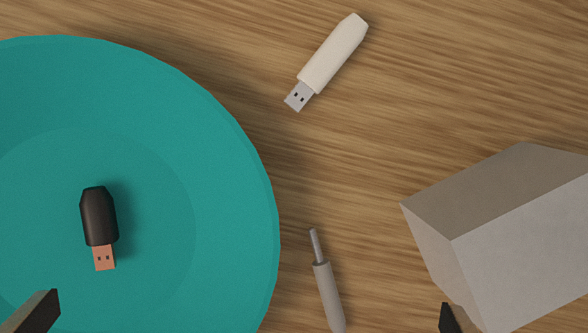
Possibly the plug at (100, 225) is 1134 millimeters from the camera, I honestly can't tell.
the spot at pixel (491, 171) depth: 223 millimeters
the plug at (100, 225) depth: 206 millimeters
